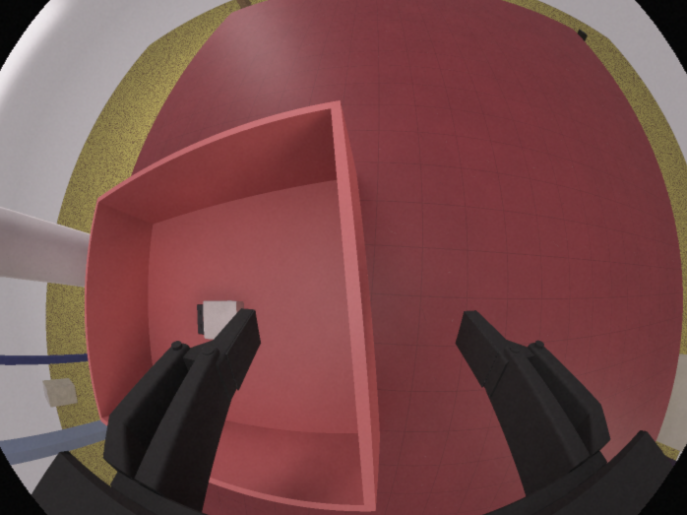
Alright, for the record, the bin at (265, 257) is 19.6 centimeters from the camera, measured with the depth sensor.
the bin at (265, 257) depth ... 19.6 centimeters.
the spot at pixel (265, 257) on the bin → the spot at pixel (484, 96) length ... 28.6 centimeters.
